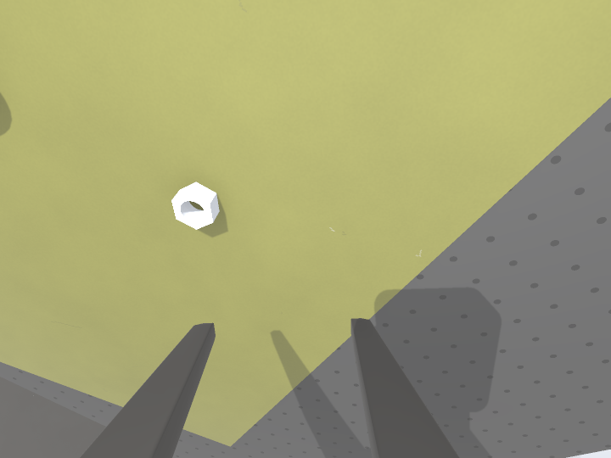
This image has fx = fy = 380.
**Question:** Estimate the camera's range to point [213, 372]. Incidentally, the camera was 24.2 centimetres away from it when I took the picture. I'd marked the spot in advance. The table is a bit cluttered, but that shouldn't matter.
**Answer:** 24.2 centimetres

